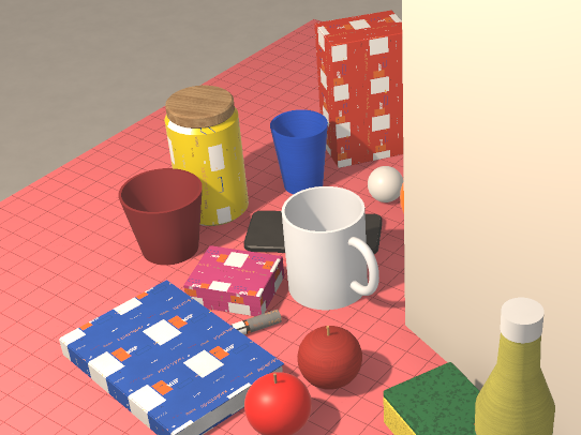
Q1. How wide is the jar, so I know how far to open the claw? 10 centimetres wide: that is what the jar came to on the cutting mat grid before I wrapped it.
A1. 10 centimetres

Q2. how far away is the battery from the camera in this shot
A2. 140.1 centimetres

